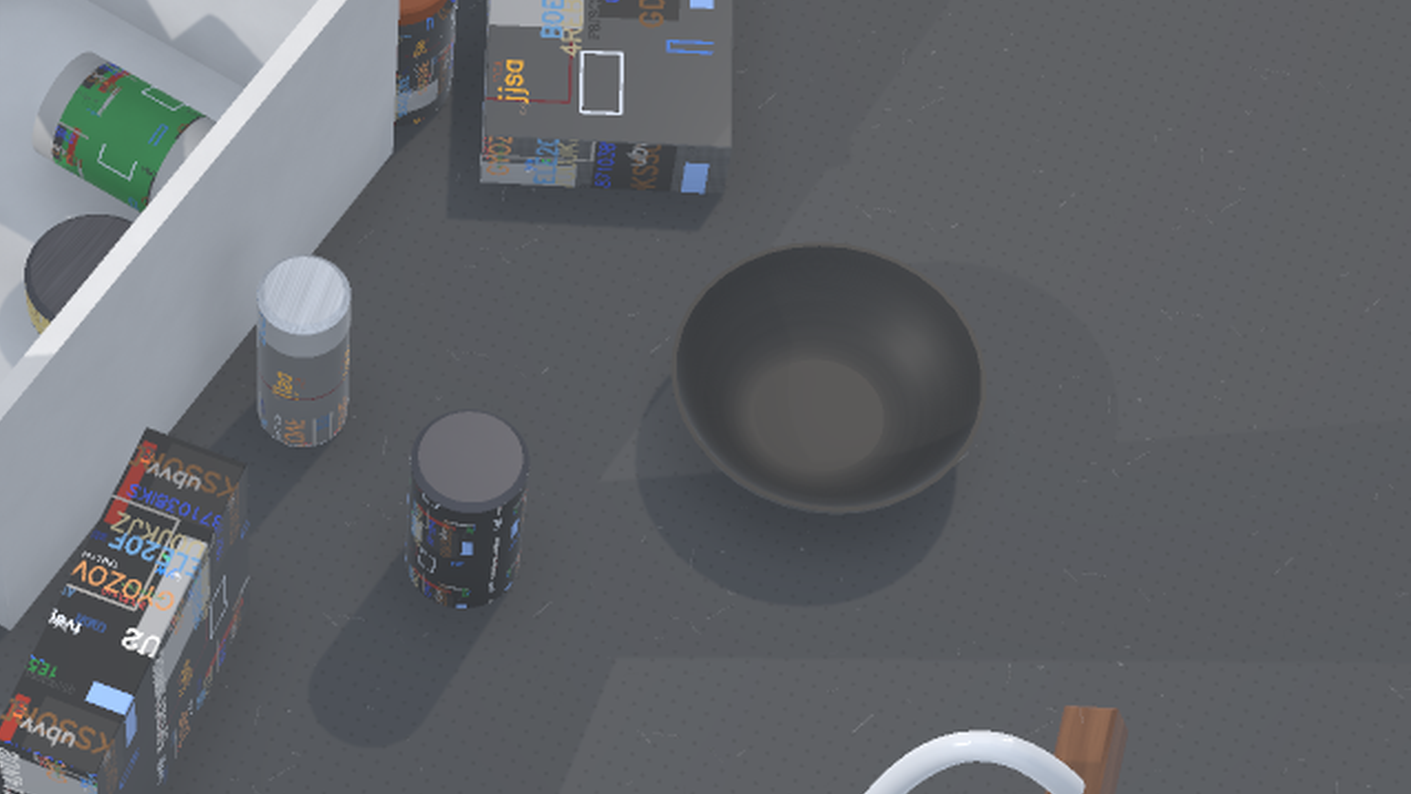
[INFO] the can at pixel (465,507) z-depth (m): 2.17
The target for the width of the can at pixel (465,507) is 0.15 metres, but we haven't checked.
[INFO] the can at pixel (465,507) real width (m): 0.06
